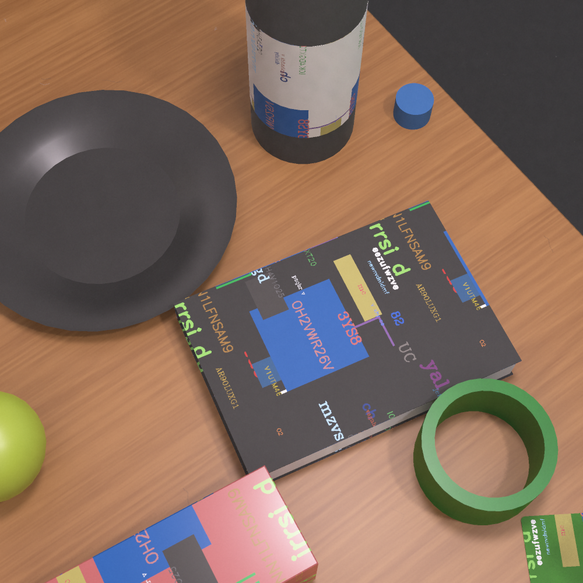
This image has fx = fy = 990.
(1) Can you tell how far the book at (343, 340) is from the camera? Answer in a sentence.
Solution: Relative to the camera, the book at (343, 340) sits at a depth of 29 in.
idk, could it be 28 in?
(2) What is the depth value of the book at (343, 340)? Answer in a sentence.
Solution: Measured from the camera, the book at (343, 340) is 29 in away.
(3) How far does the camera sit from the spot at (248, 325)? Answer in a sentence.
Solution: Measured from the camera, the spot at (248, 325) is 29.1 in away.
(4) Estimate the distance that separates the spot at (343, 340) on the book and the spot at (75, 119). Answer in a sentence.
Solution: A string stretched from the spot at (343, 340) on the book to the spot at (75, 119) would measure 11.9 in.
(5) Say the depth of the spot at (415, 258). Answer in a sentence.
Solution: The distance between the lens and the spot at (415, 258) is 30.1 in.
